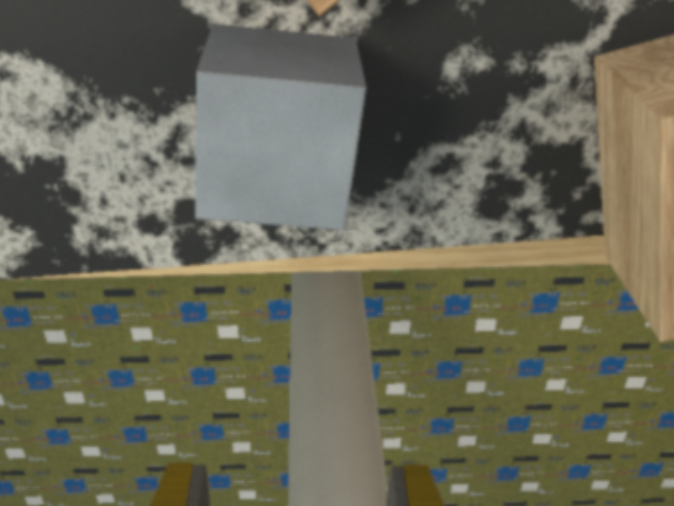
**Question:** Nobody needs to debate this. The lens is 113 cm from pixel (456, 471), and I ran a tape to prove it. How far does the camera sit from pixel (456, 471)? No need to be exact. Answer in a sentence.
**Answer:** Relative to the camera, pixel (456, 471) sits at a depth of 113 cm.

